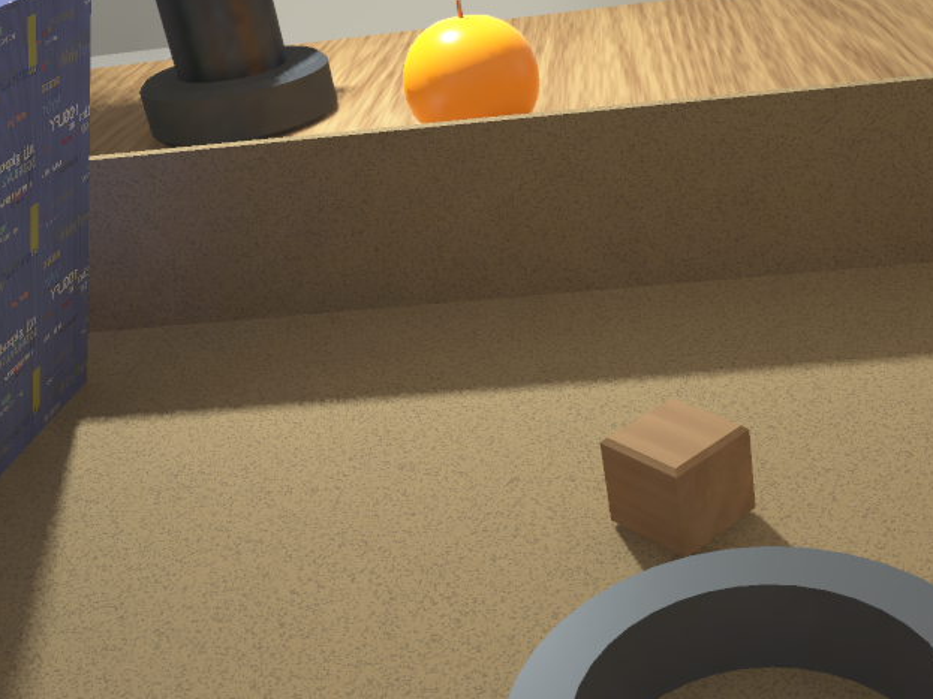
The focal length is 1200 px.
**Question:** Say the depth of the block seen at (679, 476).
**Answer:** About 30.2 centimeters.

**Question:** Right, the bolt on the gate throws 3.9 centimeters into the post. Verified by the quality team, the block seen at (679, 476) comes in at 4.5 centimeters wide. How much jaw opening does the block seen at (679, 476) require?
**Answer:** 4.5 centimeters

